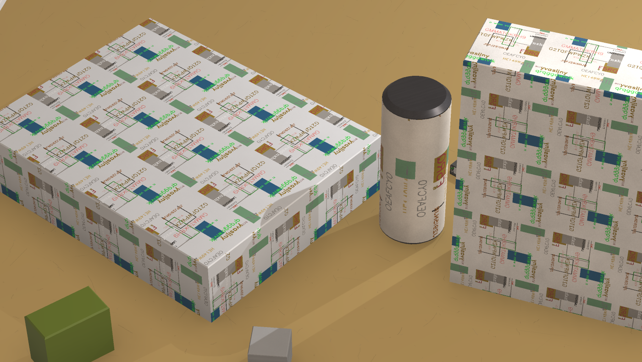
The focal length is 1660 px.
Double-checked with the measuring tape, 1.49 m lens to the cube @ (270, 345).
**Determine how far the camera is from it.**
1.49 m.

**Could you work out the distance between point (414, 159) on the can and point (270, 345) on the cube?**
Approximately 0.23 m.

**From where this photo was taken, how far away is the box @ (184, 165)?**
Approximately 1.63 m.

